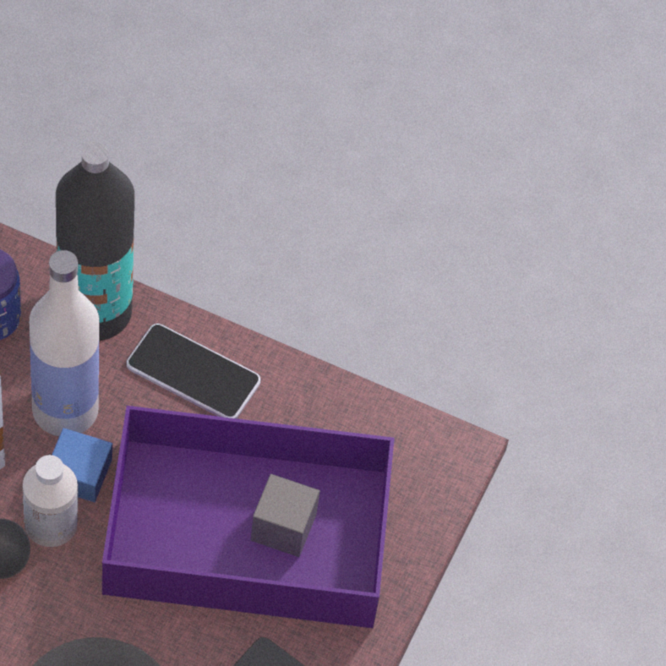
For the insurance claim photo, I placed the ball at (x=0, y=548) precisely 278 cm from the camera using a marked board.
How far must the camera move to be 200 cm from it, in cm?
78

